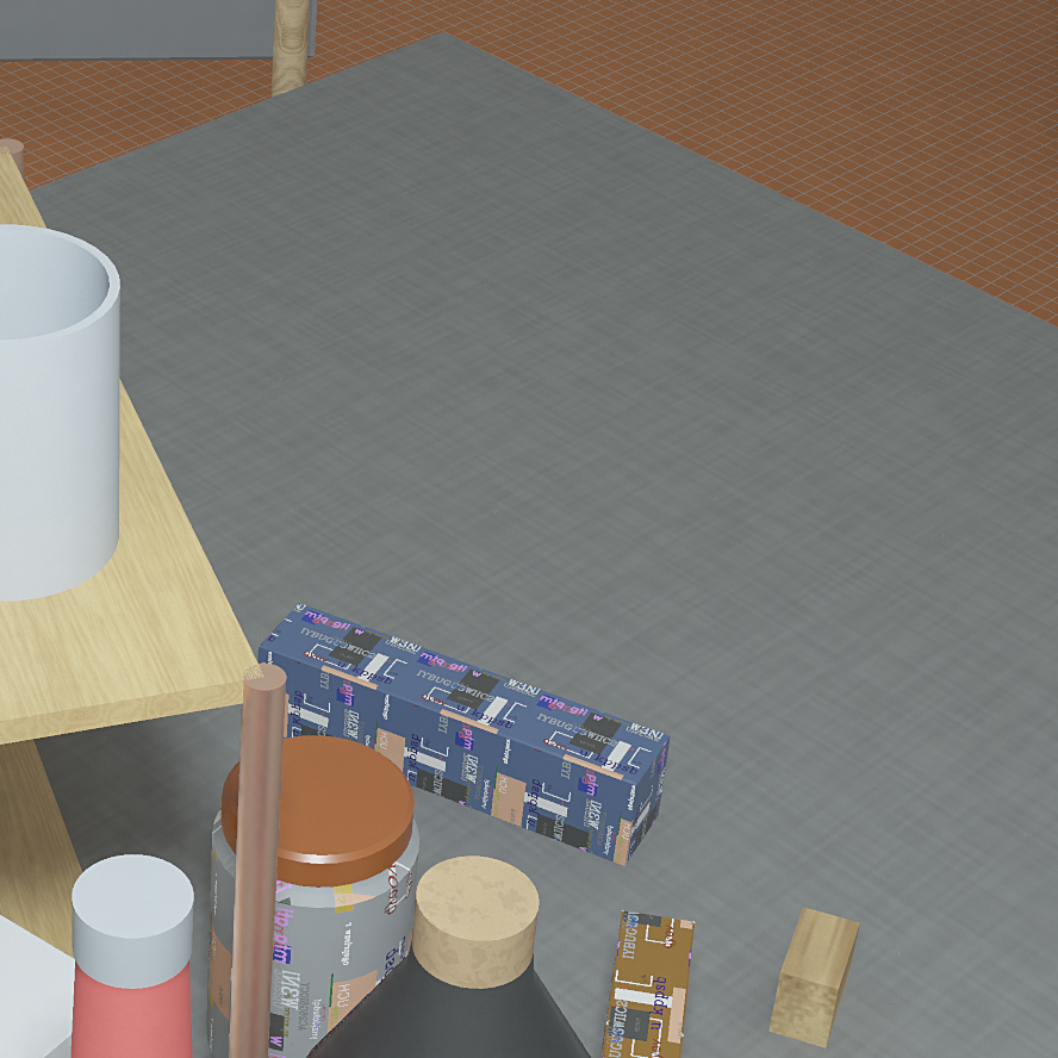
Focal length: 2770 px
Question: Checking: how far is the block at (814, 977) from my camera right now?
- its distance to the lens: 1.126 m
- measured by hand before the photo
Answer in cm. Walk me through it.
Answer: Depth ~ 112.6 cm (given)
So the depth is 112.6 cm.
